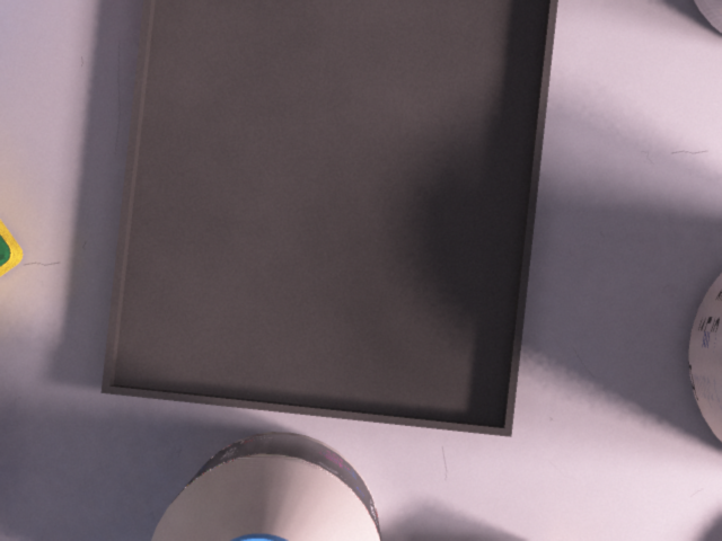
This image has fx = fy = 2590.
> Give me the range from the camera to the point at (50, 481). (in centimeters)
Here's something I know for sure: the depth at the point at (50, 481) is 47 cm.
47 cm
